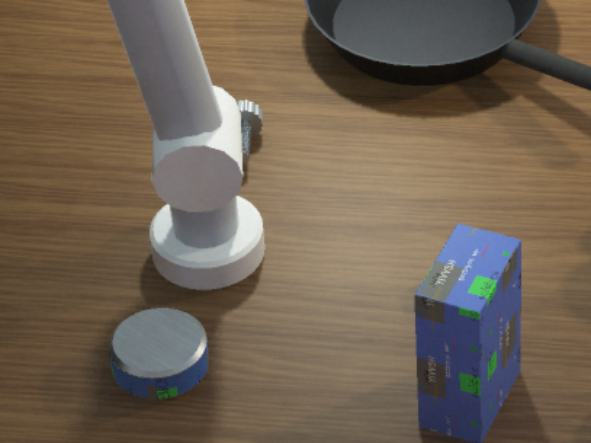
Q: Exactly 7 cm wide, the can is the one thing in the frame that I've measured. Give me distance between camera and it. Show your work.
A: Actual size ≈ 7.0 cm, as given
Edge pixels: (109, 353), (208, 353)
Size in the image = 208 - 109 = 99 px
Focal length ≈ 2460 px
Depth = focal length × actual size / size in the image = 2460 × 7.0 / 99 = 173.9 cm
